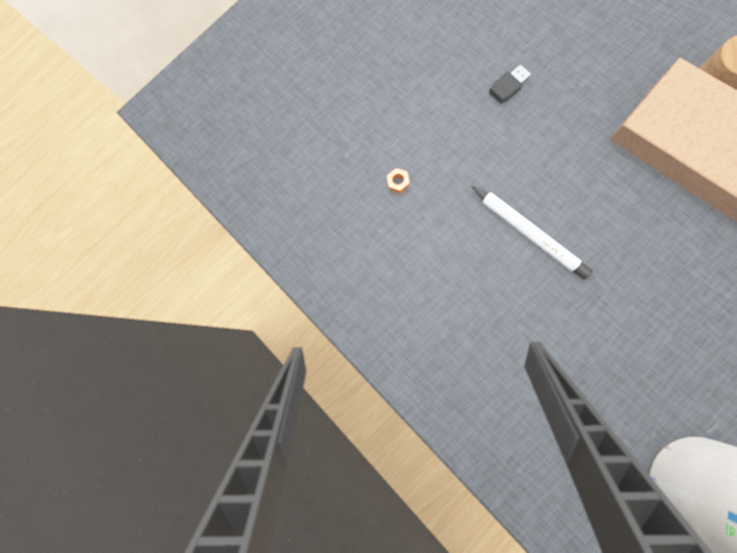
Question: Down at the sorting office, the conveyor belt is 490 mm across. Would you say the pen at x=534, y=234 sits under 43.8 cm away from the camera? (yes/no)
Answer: yes

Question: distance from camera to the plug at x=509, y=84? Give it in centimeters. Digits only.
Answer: 31.4

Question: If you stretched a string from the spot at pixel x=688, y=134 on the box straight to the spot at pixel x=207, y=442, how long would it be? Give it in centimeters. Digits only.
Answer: 62.6

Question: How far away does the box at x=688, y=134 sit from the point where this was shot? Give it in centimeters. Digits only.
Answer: 27.8

